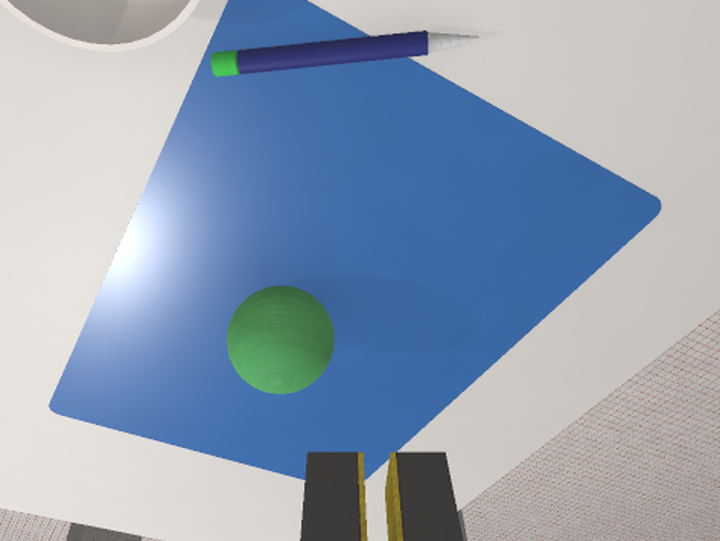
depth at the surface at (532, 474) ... 2.249 m
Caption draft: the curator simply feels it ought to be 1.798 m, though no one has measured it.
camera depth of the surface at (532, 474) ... 2.249 m
